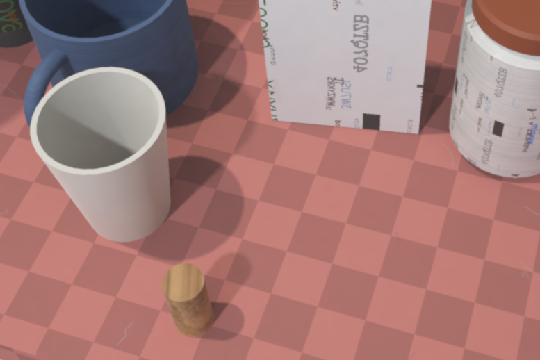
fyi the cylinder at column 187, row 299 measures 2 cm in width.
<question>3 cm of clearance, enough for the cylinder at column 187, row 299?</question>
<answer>Yes</answer>
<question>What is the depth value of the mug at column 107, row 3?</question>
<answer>62 cm</answer>
